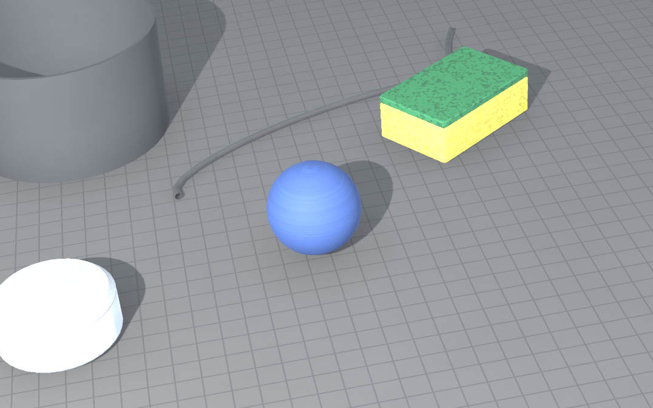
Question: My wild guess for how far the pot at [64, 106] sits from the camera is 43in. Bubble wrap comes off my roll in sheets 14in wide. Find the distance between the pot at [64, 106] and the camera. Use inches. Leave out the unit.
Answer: 38.5

